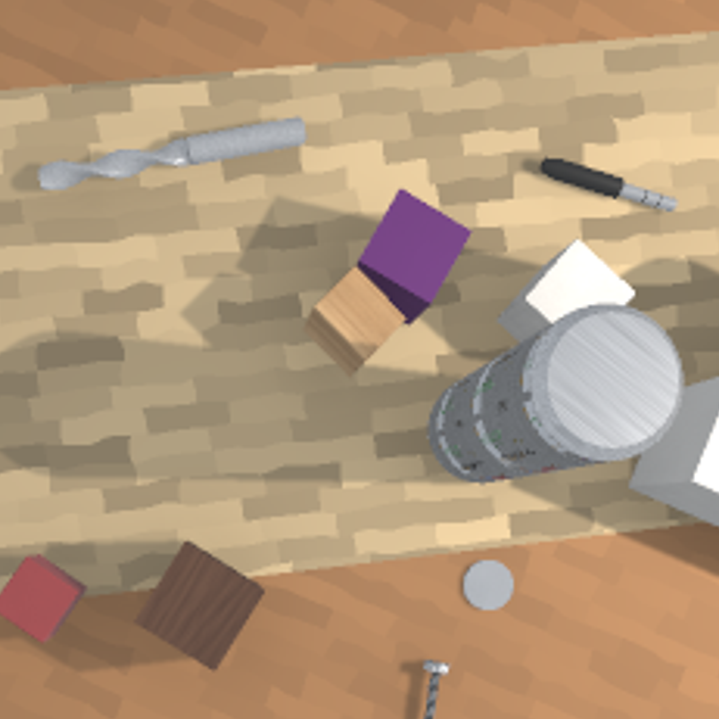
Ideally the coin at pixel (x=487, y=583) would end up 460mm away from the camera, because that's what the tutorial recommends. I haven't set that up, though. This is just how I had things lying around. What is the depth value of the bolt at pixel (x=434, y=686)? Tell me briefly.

Relative to the camera, the bolt at pixel (x=434, y=686) sits at a depth of 365mm.

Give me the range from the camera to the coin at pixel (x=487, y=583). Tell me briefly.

The coin at pixel (x=487, y=583) sits 387mm from the camera.

